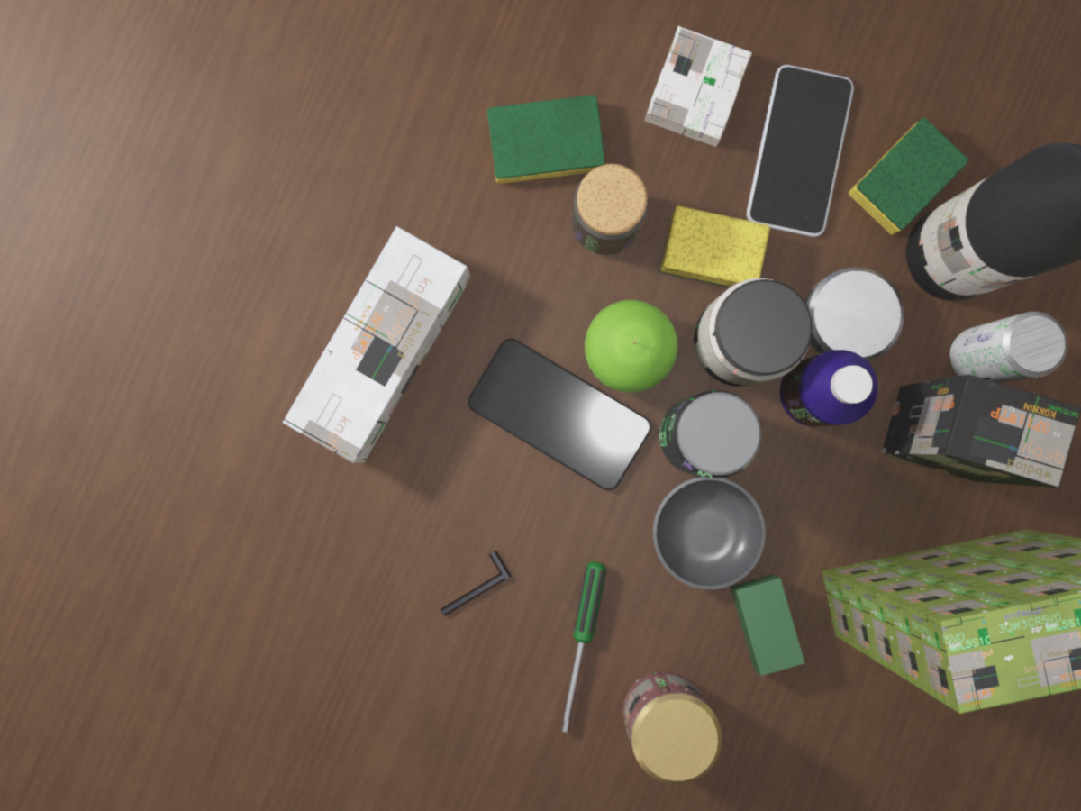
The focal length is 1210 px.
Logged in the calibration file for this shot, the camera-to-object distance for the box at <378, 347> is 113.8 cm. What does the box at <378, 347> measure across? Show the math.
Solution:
Depth = 113.8 cm (your figure)
Opposite edges: (340, 324), (417, 369)
Size in the image = sqrt((417 - 340)^2 + (369 - 324)^2) = 89 px
Physical size = depth * size in the image / focal length = 113.8 * 89 / 1210 = 8.4 cm
